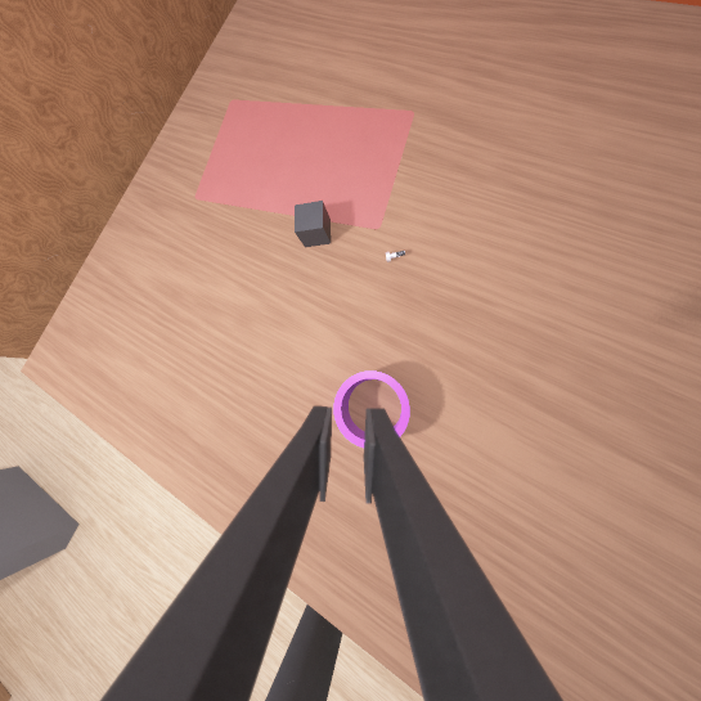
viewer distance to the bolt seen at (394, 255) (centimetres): 38.8
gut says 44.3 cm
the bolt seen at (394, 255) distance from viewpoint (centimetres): 38.8
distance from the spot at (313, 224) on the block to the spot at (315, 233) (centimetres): 1.3
